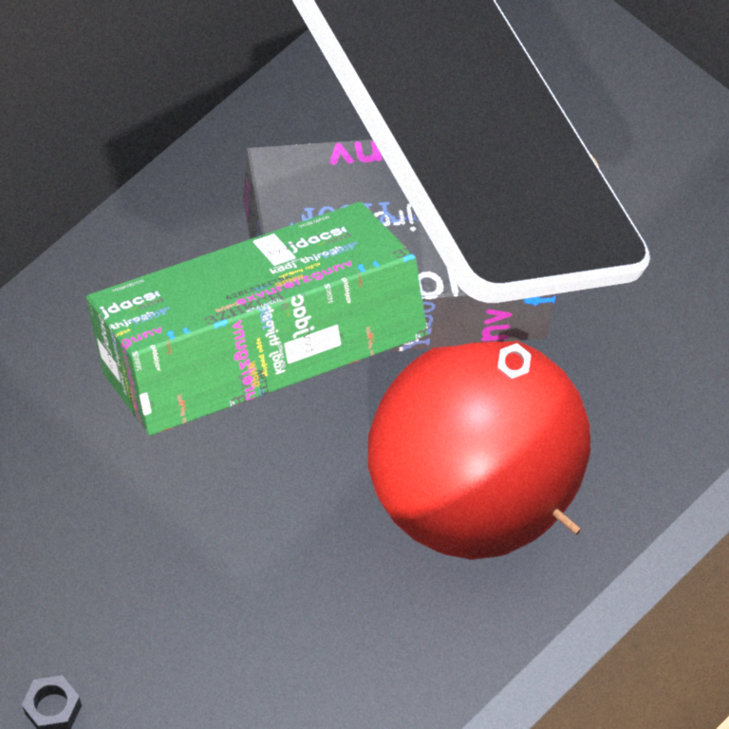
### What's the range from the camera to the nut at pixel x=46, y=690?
Approx. 99.4 cm.

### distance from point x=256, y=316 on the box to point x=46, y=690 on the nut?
Approx. 16.9 cm.

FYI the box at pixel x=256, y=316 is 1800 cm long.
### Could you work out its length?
It looks closer to 10 cm, so I'd double-check that 1800 cm.

